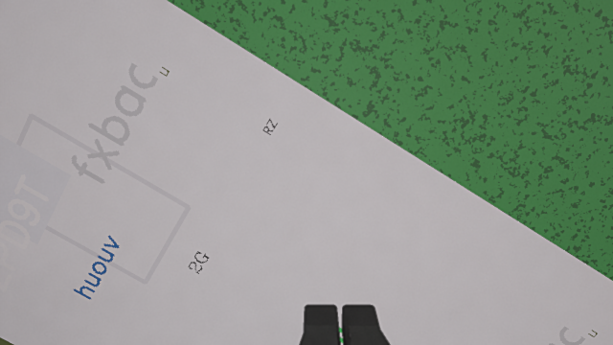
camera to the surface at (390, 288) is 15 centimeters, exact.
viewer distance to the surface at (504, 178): 13.9 centimeters
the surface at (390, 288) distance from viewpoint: 15 centimeters
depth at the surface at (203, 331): 15.8 centimeters
